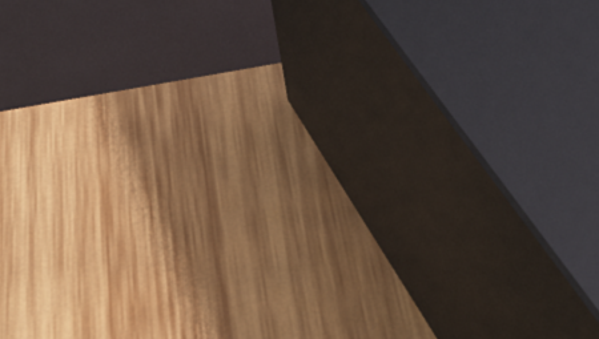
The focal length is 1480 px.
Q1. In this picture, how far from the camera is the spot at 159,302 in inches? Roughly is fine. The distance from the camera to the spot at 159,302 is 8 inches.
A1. 8 inches

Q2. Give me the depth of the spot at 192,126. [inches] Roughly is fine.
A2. 9 inches

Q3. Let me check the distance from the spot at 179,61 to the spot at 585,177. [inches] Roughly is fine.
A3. 10 inches

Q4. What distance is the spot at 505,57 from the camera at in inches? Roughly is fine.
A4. 6 inches

